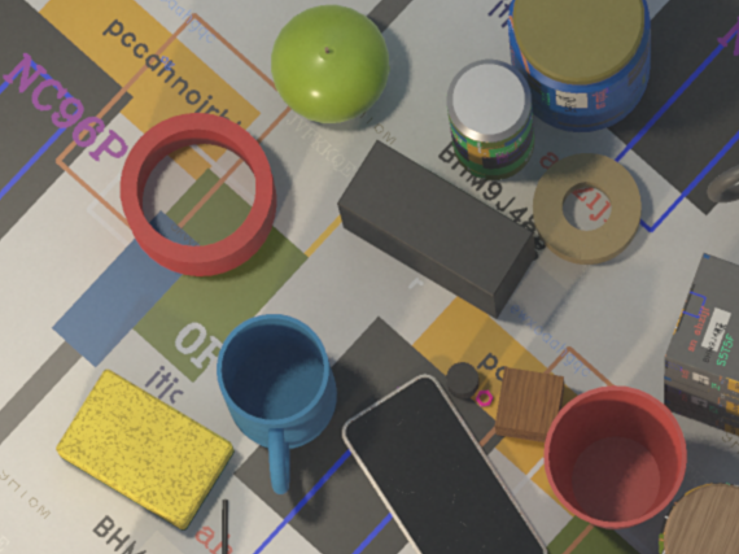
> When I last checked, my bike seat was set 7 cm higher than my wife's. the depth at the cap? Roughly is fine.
~397 cm
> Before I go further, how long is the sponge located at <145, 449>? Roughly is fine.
~10 cm
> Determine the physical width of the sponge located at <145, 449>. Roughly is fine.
~6 cm
